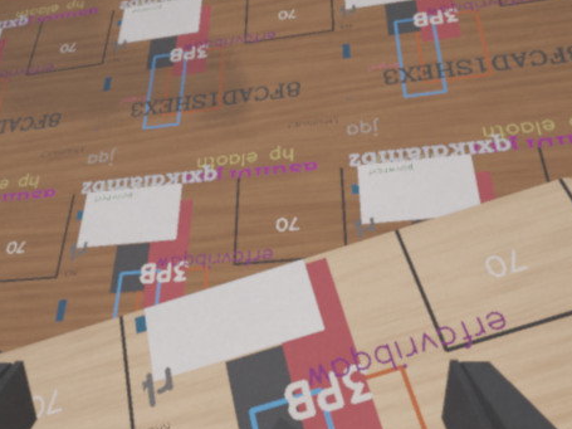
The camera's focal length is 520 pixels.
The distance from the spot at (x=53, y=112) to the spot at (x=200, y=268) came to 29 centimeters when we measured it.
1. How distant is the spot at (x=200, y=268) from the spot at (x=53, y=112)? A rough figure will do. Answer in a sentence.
The direct distance between the spot at (x=53, y=112) and the spot at (x=200, y=268) works out to 29 centimeters.
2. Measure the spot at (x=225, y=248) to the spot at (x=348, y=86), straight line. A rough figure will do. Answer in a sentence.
The straight-line distance between the spot at (x=225, y=248) and the spot at (x=348, y=86) is 22 centimeters.
